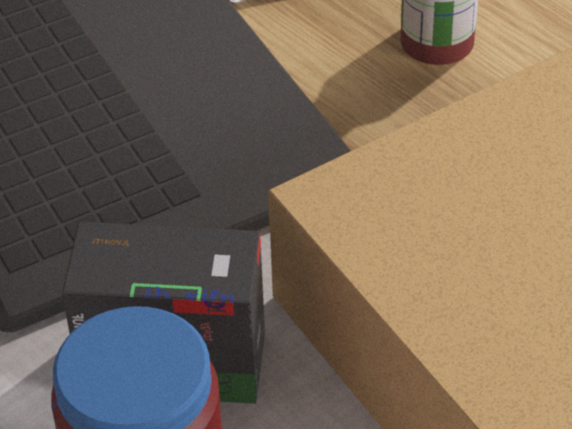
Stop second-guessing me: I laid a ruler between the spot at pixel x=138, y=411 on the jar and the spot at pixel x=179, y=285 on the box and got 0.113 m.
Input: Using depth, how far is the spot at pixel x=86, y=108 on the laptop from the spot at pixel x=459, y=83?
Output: roughly 0.218 m
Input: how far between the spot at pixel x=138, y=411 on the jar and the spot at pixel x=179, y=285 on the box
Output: 0.113 m
